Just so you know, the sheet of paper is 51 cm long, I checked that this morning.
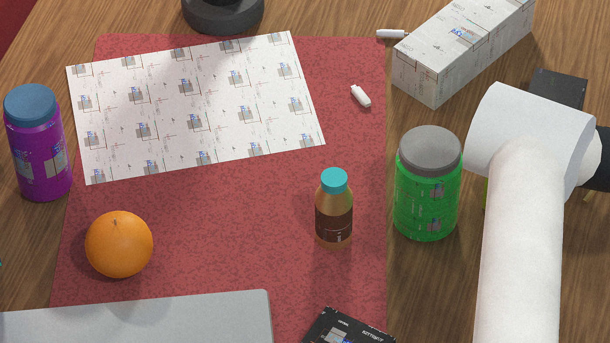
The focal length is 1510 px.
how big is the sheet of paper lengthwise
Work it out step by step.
Physical span = 51.0 cm (given)
Answer: 51.0 cm
